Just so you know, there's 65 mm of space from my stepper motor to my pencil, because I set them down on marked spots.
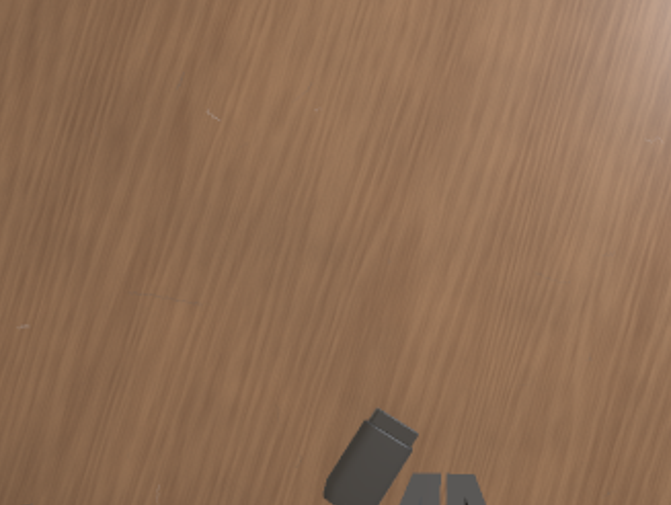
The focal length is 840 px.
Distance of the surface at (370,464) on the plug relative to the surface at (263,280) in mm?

~82 mm.

